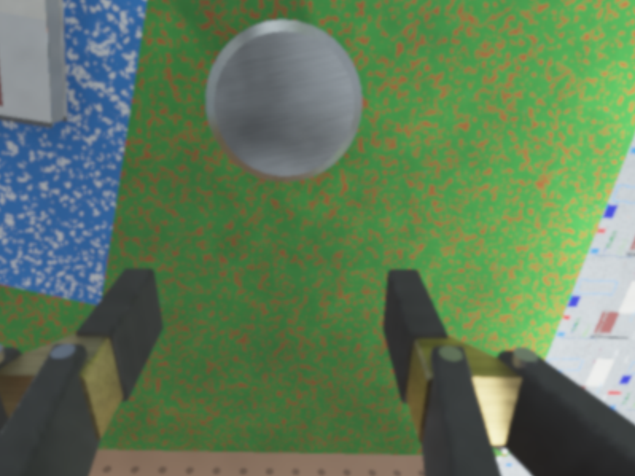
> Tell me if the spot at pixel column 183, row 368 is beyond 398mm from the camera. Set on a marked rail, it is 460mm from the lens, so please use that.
Yes.
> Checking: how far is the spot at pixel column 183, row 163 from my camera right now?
372mm.
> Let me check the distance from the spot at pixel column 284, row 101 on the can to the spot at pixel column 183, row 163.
182mm.
